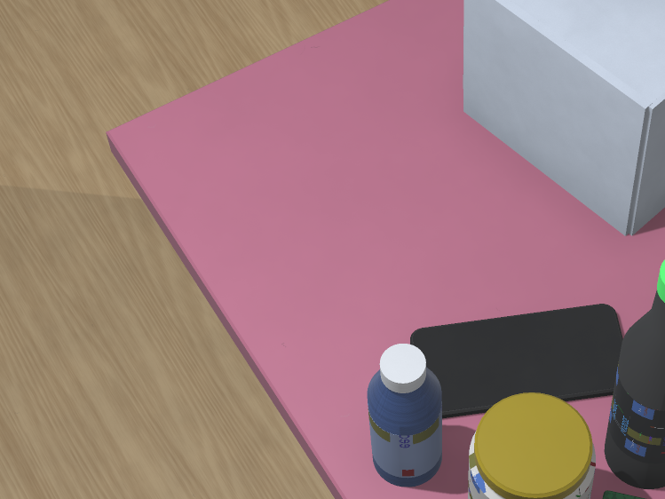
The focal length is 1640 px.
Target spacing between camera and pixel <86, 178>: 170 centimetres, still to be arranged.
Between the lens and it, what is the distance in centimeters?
about 228.8 centimetres

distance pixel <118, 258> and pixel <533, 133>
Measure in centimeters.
about 103.7 centimetres

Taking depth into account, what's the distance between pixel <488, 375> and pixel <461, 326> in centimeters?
about 4.6 centimetres

